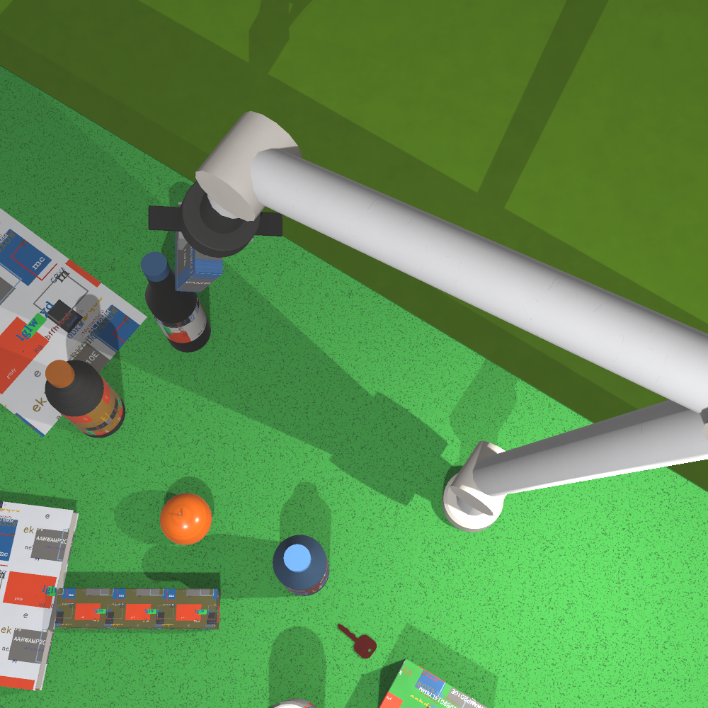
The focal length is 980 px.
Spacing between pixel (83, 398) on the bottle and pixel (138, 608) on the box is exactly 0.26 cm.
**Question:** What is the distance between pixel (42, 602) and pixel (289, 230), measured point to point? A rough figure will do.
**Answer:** 1.38 m.

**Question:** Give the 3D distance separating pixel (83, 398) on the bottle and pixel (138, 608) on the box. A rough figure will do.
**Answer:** I think there's been a mix-up: it looks like 0.26 m, not 0.26 cm.

